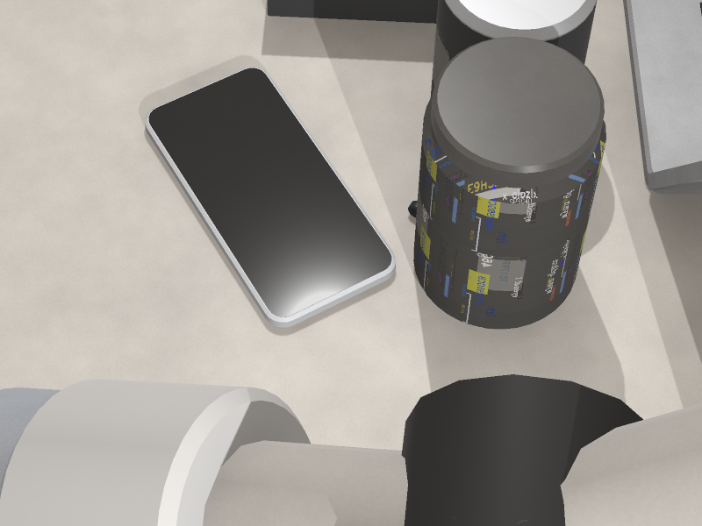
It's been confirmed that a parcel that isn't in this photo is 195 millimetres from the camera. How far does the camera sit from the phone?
860 millimetres
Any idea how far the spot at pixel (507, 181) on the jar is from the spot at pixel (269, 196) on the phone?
170 millimetres
